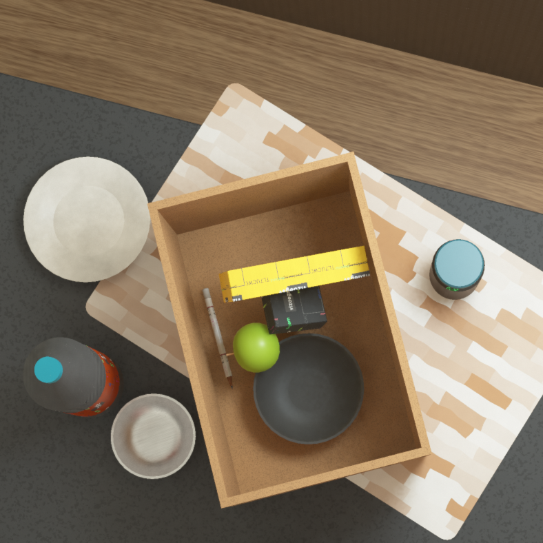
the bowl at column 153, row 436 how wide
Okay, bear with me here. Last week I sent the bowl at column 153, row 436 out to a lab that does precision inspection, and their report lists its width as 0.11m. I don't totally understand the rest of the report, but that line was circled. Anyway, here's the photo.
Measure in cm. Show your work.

Real size: about 11.0 cm (your figure)
There's nothing to calculate: the width is 11.0 cm.
